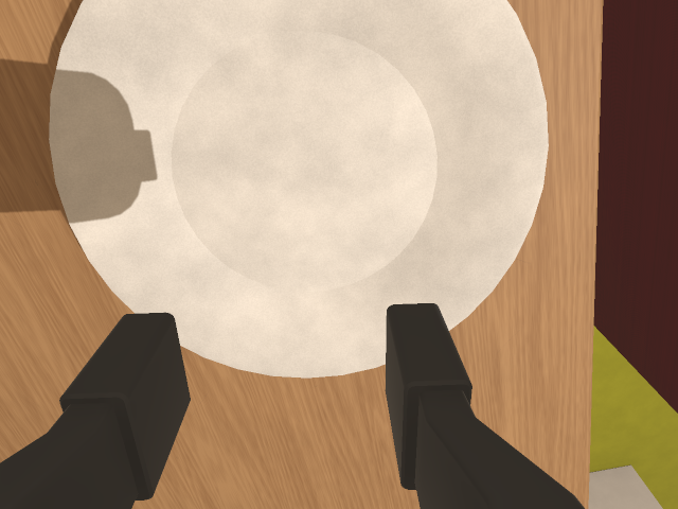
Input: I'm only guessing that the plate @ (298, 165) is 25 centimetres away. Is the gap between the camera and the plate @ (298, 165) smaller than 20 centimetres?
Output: no
